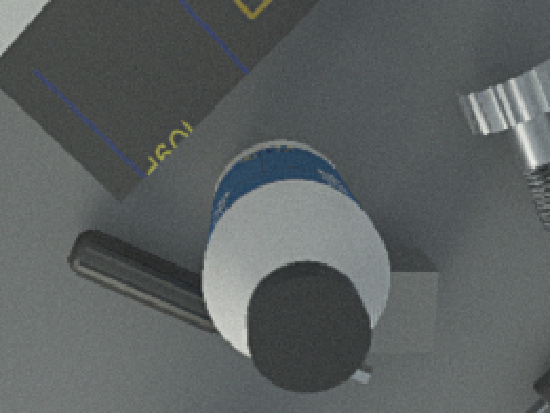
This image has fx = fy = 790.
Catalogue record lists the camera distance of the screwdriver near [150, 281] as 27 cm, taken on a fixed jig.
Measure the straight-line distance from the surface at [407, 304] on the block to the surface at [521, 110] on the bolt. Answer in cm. 7 centimetres
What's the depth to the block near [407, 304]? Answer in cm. 26.3 centimetres
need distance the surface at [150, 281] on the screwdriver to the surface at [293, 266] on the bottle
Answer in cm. 11.1 centimetres
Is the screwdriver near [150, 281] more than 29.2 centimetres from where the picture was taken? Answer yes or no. No
